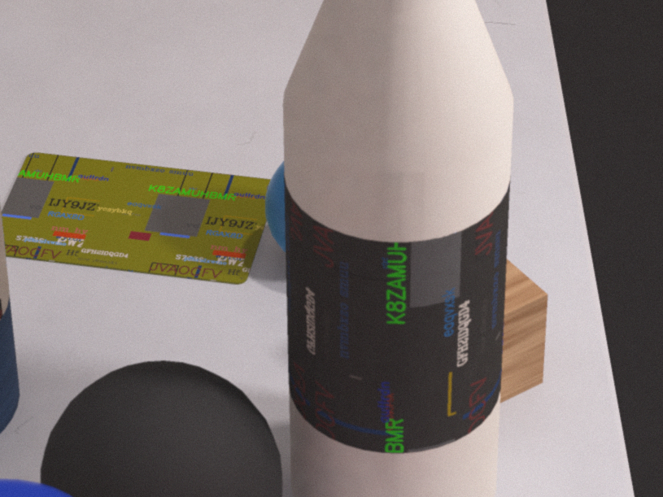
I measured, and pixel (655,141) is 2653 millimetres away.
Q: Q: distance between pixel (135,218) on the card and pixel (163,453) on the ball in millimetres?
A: Around 227 millimetres.
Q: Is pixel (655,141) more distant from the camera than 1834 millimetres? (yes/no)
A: Yes.
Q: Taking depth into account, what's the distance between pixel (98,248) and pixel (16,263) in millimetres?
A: Around 32 millimetres.
